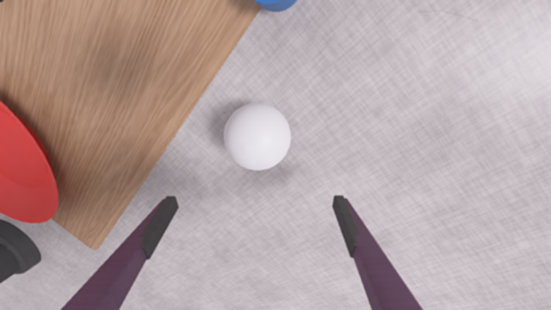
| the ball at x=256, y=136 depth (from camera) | 11.4 cm |
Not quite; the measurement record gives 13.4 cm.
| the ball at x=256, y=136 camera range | 13.4 cm |
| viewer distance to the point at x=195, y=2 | 15.4 cm |
